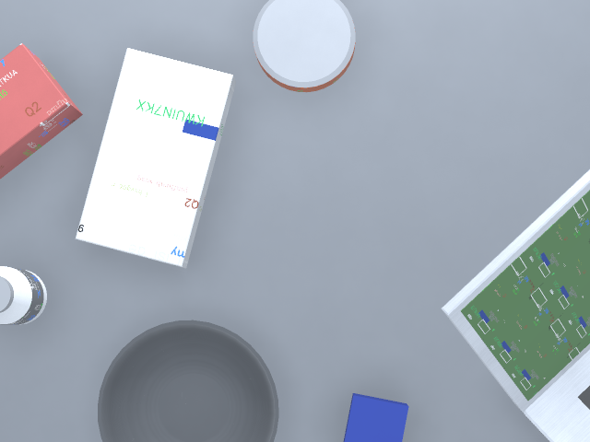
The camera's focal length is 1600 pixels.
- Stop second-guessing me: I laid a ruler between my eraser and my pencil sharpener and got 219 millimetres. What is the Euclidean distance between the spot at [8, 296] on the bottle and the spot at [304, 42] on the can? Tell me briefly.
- approx 319 millimetres
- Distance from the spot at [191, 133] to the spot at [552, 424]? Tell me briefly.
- Estimated: 382 millimetres.
